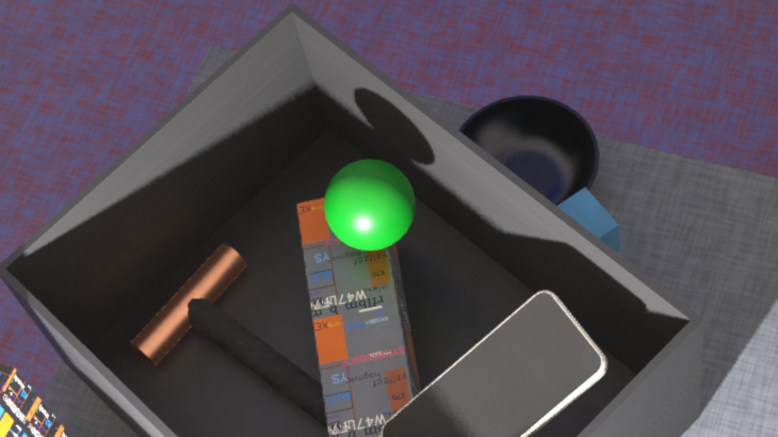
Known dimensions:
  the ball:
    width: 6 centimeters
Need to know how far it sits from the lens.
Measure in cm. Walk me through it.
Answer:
True size = 6.0 cm, as given
Edges: (330, 224), (410, 184)
Apparent size = √((410 − 330)² + (224 − 184)²) = 89 px
Focal length ≈ 1710 px
Distance from the camera = focal length × true size / apparent size = 1710 × 6.0 / 89 = 115.3 cm
